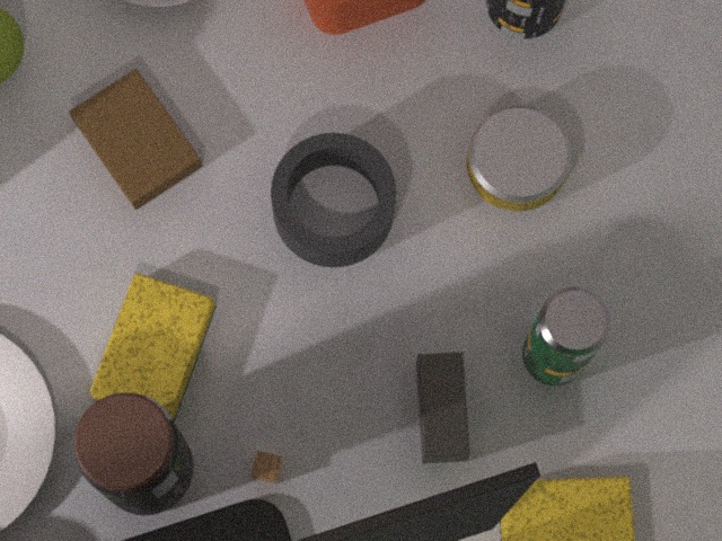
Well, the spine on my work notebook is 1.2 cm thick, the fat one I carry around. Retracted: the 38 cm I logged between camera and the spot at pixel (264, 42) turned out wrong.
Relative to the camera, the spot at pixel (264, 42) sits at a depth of 145 cm.
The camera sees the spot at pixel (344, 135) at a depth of 138 cm.
